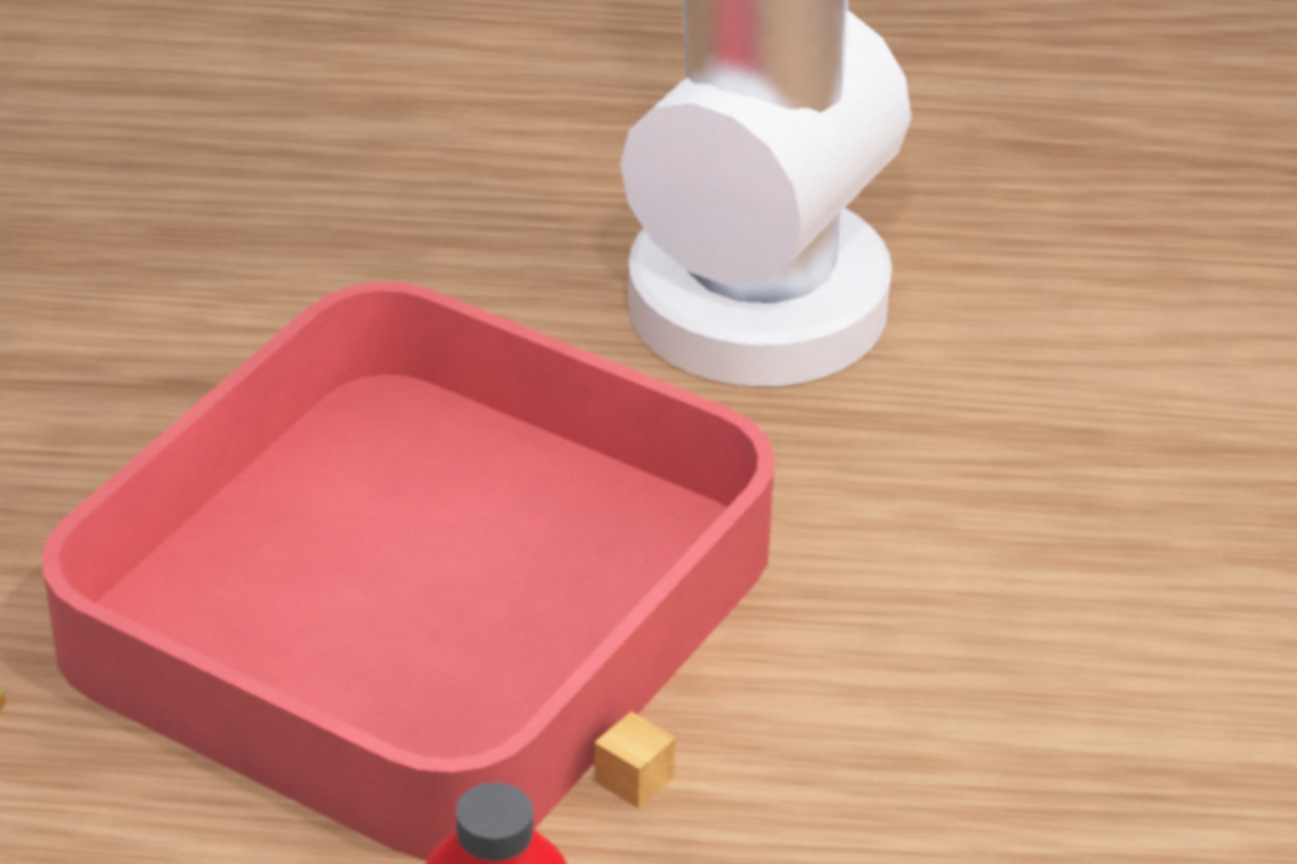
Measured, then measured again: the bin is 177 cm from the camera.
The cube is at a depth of 161 cm.
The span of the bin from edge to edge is 32 cm.
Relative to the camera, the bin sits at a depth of 177 cm.
